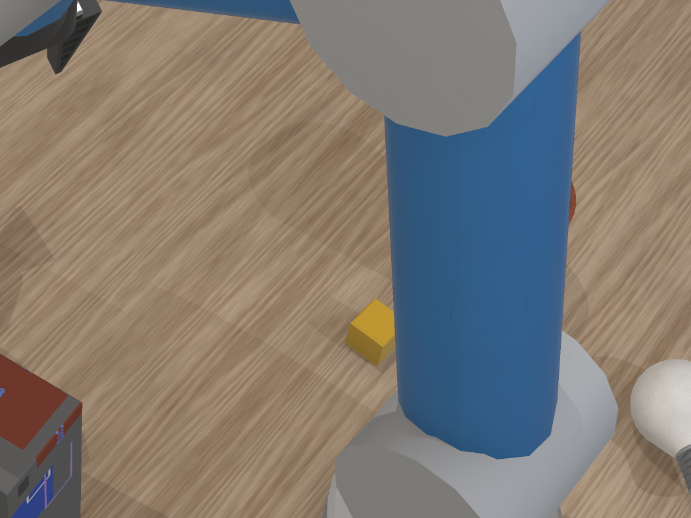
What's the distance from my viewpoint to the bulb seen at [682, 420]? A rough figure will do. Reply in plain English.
The bulb seen at [682, 420] sits 1 m from the camera.
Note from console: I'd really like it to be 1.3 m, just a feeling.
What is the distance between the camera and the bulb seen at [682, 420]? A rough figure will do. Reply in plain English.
The bulb seen at [682, 420] is at a depth of 1 m.
